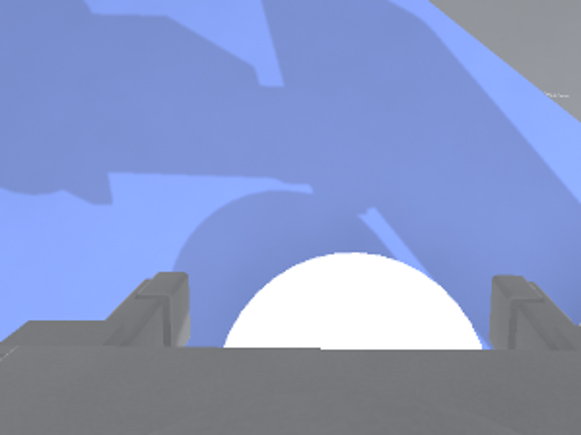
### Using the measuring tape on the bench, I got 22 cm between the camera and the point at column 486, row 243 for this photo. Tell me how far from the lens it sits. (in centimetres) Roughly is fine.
22 cm

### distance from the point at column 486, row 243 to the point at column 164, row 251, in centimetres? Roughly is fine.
approx. 13 cm

